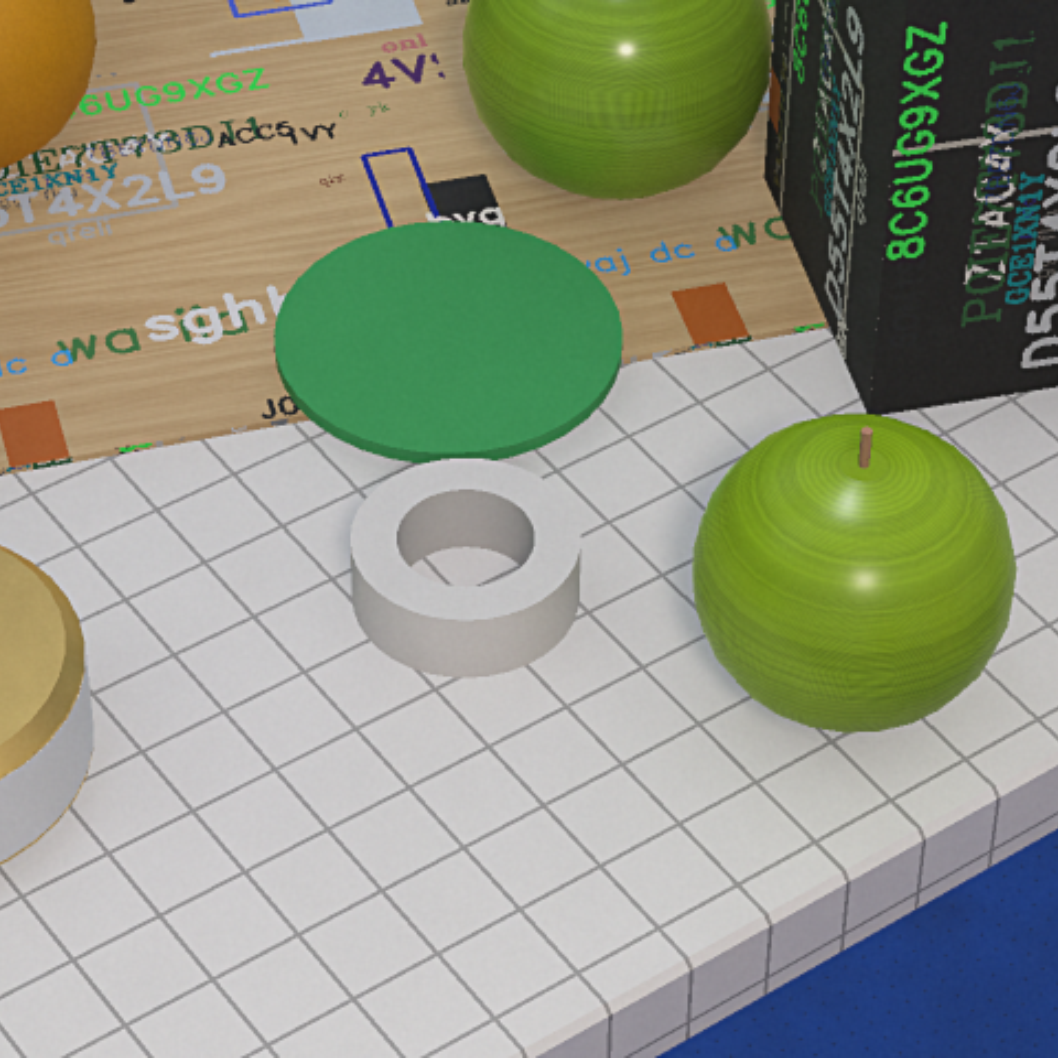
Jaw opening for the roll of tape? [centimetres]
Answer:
5.2
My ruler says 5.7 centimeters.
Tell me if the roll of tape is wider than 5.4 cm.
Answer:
Yes
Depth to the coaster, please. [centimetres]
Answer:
108
